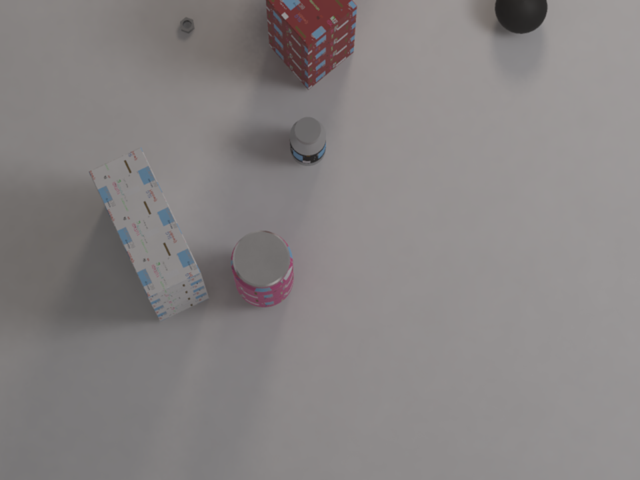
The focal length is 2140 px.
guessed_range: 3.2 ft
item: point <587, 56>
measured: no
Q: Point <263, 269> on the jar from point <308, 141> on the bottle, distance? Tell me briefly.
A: approx 0.6 ft
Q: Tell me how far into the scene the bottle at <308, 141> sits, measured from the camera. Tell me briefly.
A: Looks like 8 ft.
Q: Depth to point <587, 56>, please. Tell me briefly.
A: Roughly 8.4 ft.
